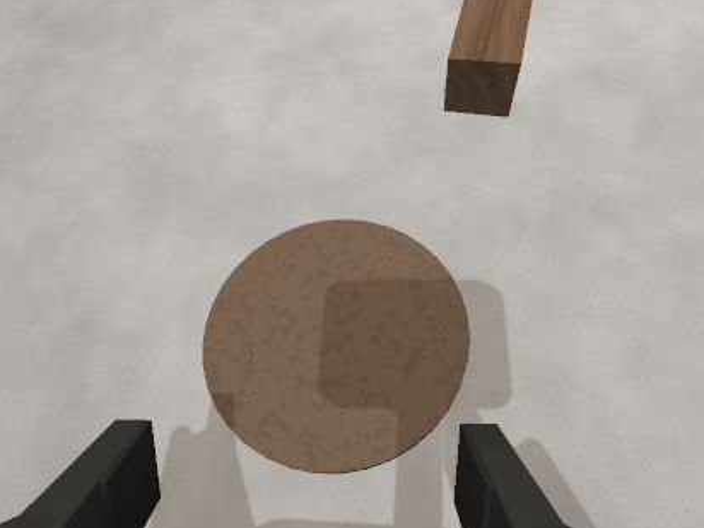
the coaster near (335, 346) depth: 17.1 centimeters
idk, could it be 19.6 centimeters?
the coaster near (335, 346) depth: 17.1 centimeters
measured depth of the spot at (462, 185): 20.7 centimeters
